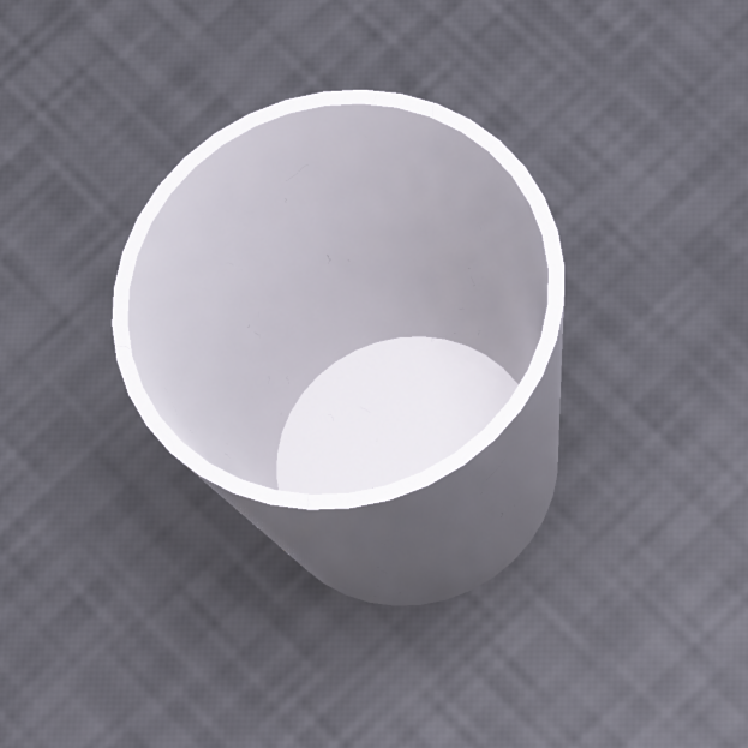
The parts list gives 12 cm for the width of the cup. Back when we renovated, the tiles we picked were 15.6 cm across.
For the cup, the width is 12 cm.
